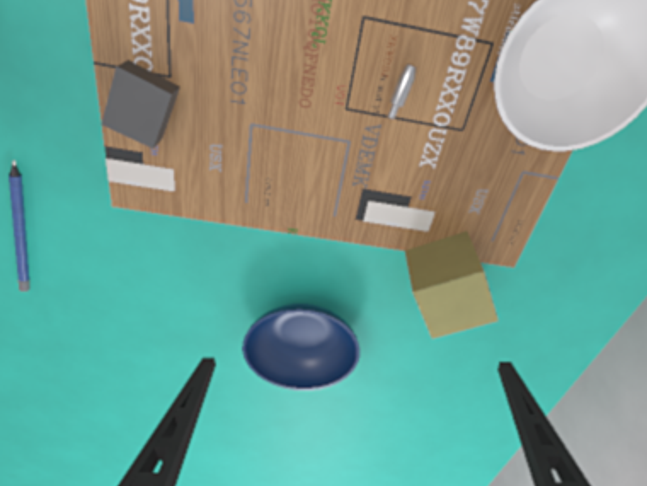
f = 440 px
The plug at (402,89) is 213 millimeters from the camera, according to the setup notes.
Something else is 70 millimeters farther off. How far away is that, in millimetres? 283 millimeters
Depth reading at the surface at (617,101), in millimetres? ~204 millimeters
